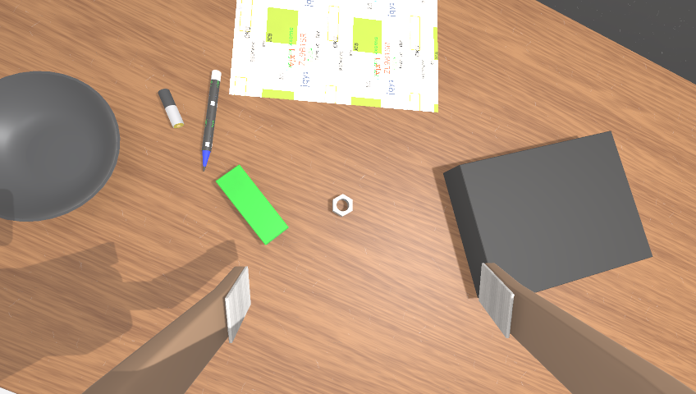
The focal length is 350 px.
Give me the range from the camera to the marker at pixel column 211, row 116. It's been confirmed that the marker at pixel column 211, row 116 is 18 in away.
18 in
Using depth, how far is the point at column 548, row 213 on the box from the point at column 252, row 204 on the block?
15.2 in
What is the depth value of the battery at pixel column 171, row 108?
17.7 in
